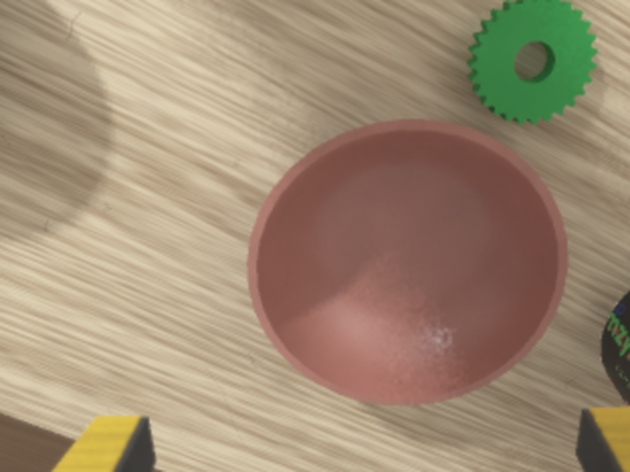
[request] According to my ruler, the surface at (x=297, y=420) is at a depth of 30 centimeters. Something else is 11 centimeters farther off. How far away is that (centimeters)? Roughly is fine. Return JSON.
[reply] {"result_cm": 41}
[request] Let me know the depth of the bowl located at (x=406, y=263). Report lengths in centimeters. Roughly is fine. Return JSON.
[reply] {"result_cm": 25}
